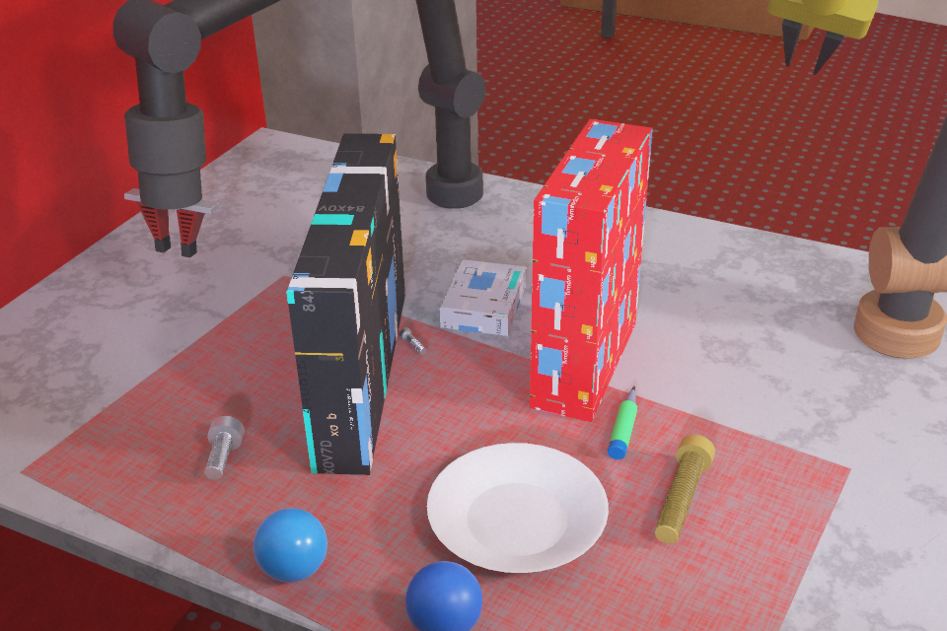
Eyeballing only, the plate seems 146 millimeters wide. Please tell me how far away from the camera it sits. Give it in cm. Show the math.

True size ≈ 14.7 cm
Edges: (427, 507), (608, 507)
Apparent size = 608 - 427 = 181 px
Focal length ≈ 1090 px
Depth = focal length * true size / apparent size = 1090 * 14.7 / 181 = 88.5 cm
